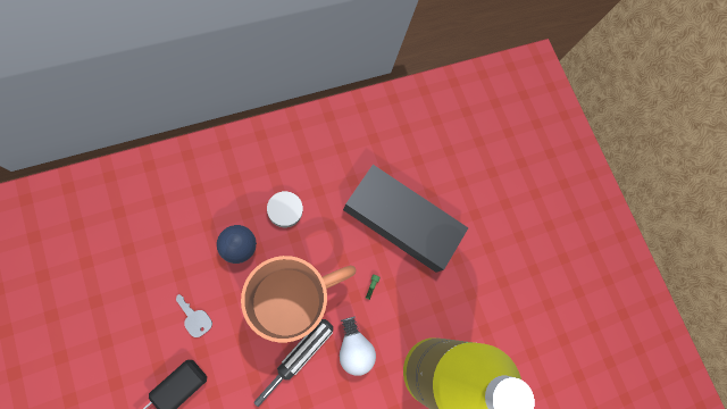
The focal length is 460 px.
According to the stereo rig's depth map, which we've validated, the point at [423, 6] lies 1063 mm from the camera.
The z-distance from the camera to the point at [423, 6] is 1063 mm.
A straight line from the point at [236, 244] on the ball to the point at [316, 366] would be 121 mm long.
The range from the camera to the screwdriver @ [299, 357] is 372 mm.
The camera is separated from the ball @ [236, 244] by 370 mm.
